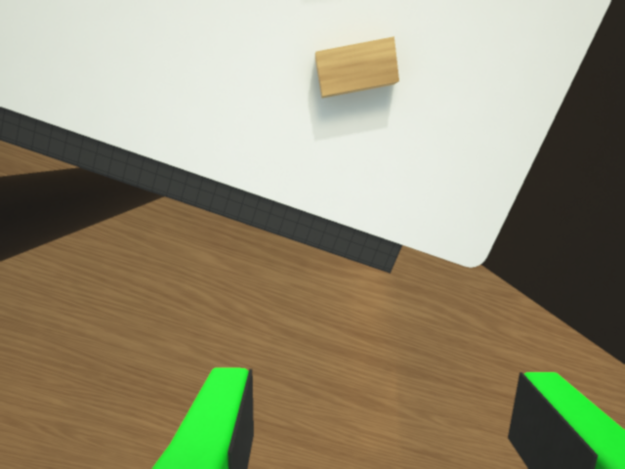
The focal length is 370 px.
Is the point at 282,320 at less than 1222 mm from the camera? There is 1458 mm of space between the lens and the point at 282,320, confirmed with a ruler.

no

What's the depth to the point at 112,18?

262 mm

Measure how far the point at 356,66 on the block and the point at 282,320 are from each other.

1292 mm

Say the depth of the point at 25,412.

1533 mm

